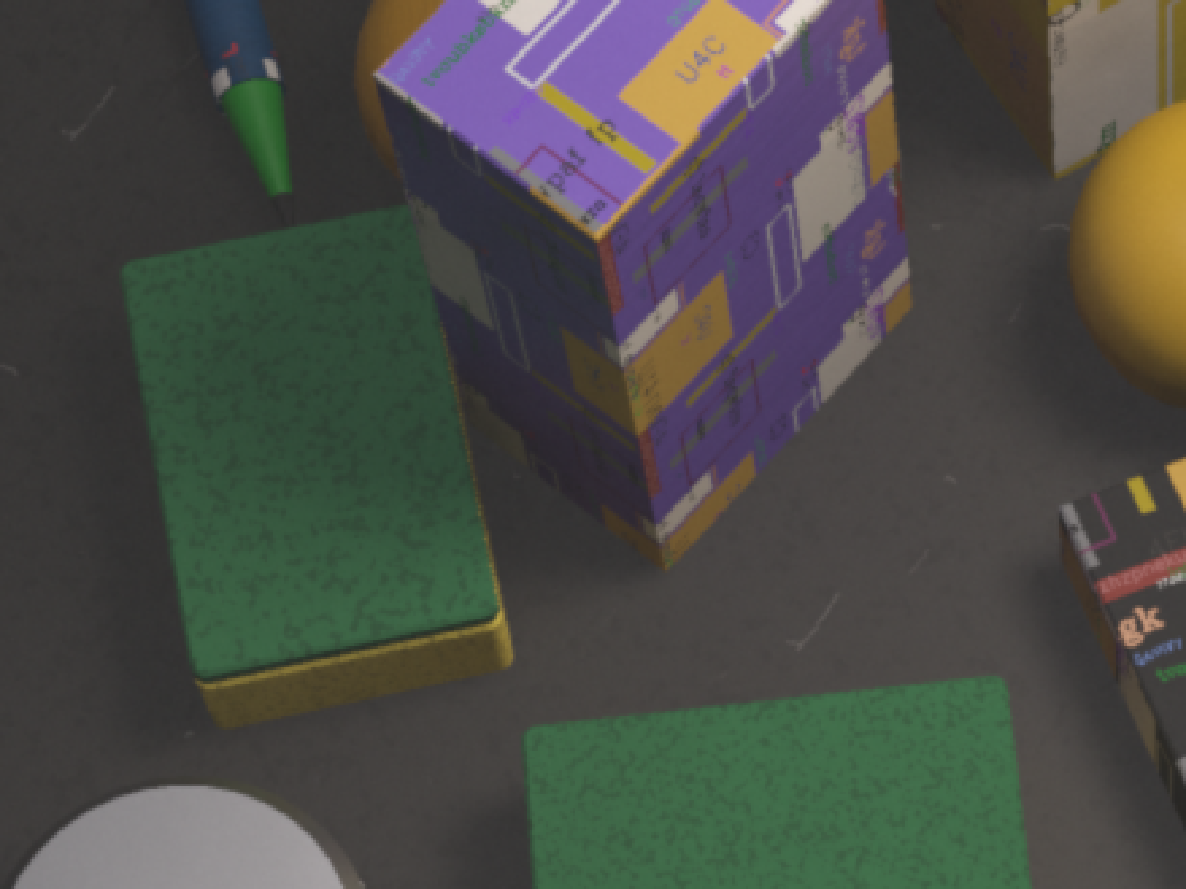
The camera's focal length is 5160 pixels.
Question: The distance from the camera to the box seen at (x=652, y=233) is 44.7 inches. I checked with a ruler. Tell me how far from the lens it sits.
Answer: 44.7 inches

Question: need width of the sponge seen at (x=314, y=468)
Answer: roughly 2.9 inches

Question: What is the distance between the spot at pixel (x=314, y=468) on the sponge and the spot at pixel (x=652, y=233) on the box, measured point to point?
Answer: roughly 5.9 inches

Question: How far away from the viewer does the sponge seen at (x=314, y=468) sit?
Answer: roughly 49 inches

